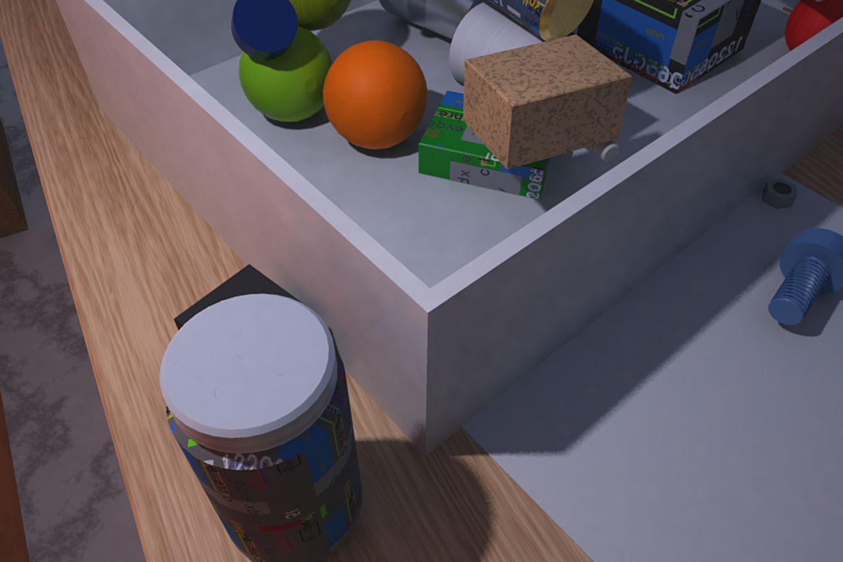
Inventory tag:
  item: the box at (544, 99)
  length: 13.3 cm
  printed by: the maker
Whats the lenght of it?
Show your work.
Actual span ≈ 13.3 cm (your figure)
There's nothing to calculate: the length is 13.3 cm.
